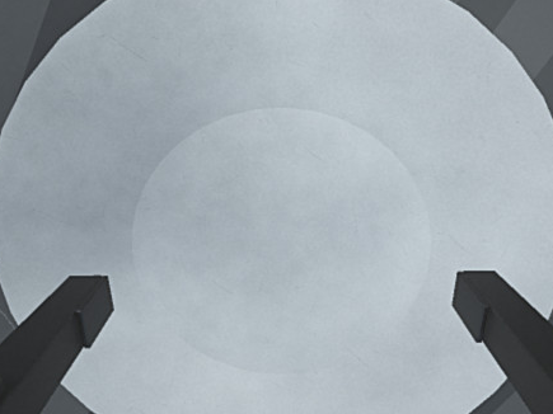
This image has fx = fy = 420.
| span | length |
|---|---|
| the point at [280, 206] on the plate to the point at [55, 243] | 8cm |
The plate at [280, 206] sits 15.3cm from the camera.
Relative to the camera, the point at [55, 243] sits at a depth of 15.1cm.
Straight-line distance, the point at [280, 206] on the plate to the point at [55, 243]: 8cm.
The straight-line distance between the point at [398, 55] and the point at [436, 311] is 9.8cm.
